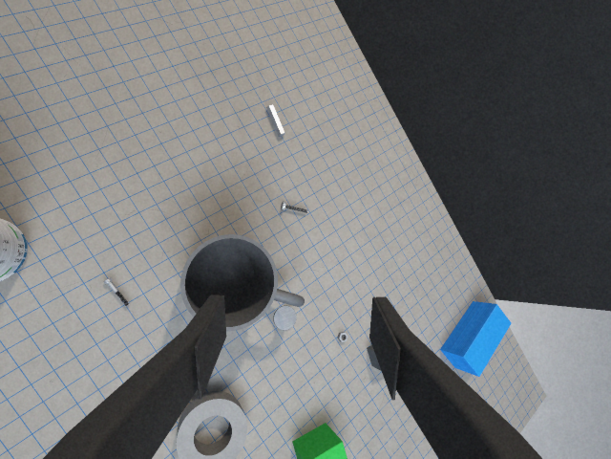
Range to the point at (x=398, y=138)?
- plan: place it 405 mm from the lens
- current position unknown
about 404 mm
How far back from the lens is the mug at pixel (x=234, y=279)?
about 303 mm
